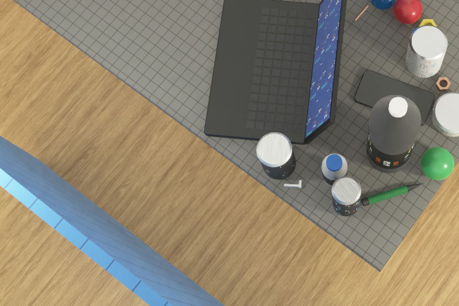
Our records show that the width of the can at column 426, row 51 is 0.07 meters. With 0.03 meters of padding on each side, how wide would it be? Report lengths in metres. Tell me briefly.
That comes to 0.13 meters.

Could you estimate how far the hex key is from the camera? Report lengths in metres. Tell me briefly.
The camera depth at the hex key is 1.52 meters.

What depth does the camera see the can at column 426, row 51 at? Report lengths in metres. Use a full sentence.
Relative to the camera, the can at column 426, row 51 sits at a depth of 1.49 meters.

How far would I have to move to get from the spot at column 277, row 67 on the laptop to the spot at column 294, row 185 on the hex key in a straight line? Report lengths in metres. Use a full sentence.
The vector from the spot at column 277, row 67 on the laptop to the spot at column 294, row 185 on the hex key has a length of 0.24 meters.

